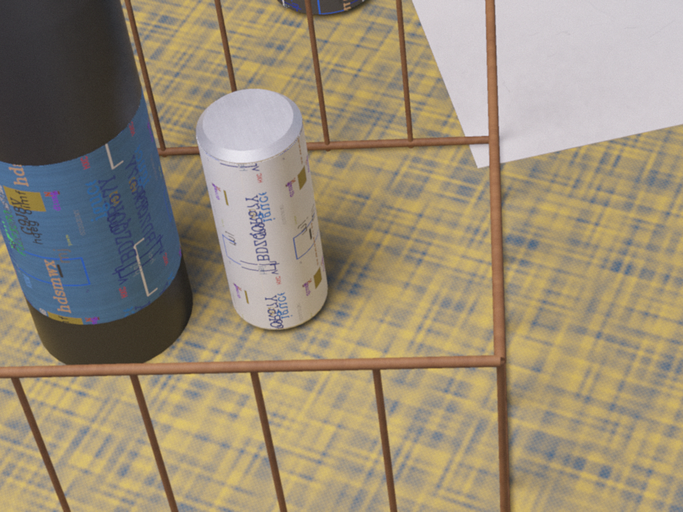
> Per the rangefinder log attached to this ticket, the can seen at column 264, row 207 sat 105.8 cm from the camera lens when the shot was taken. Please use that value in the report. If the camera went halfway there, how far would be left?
52.9 cm
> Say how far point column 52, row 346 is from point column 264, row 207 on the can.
approximately 20.5 cm
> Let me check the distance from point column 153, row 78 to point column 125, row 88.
approximately 36.7 cm
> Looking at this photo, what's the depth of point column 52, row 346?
approximately 114.8 cm
